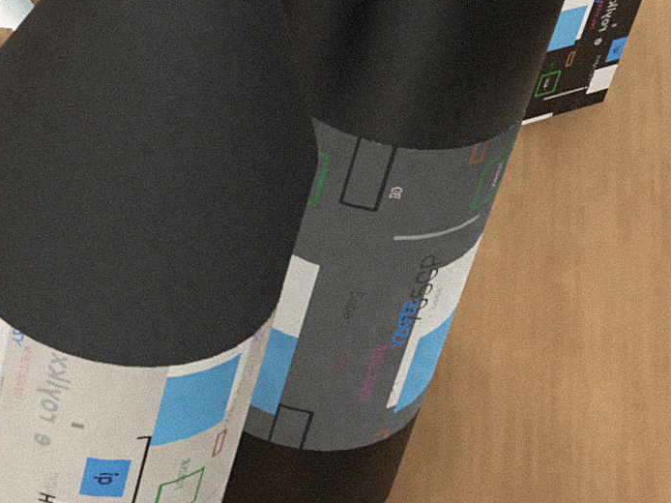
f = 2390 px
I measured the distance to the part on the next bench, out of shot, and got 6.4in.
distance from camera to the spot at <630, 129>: 35in
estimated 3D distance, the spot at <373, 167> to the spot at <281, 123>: 4in
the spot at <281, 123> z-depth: 20in
